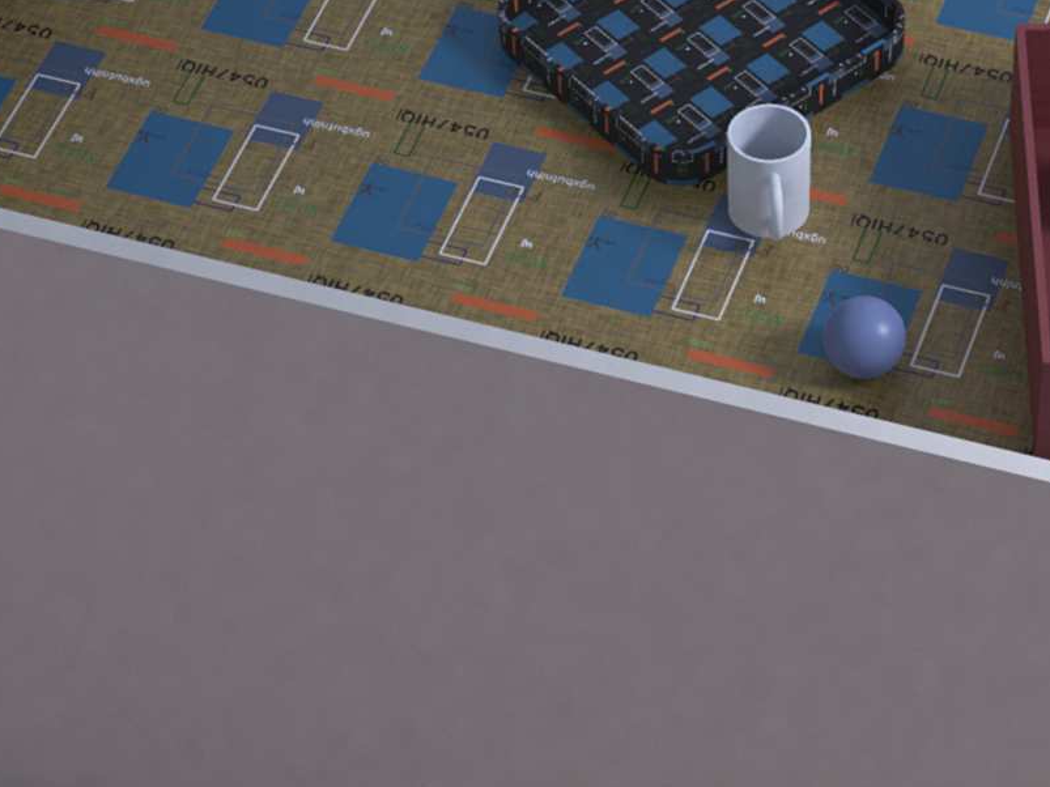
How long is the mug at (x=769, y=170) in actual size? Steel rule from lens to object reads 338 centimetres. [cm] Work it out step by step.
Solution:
Depth = 338.0 cm (from the question)
Opposite edges: (769, 105), (769, 237)
Size in the image = 237 - 105 = 132 px
Focal length: about 4070 px
Real size = depth * size in the image / focal length = 338.0 * 132 / 4070 = 11.0 cm
